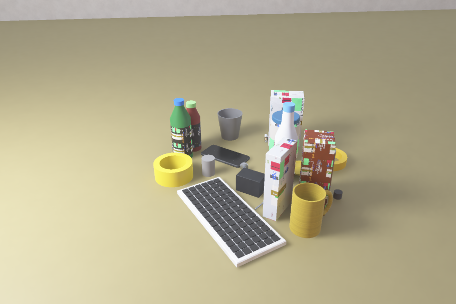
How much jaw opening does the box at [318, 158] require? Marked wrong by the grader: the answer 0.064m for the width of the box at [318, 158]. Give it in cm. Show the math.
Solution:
Distance from the camera ≈ 85.5 cm
Edge pixels: (301, 157), (333, 161)
Size in the image = √((333 − 301)² + (161 − 157)²) = 32 px
Focal length ≈ 380 px
True size = distance from the camera × size in the image / focal length = 85.5 × 32 / 380 = 7.2 cm
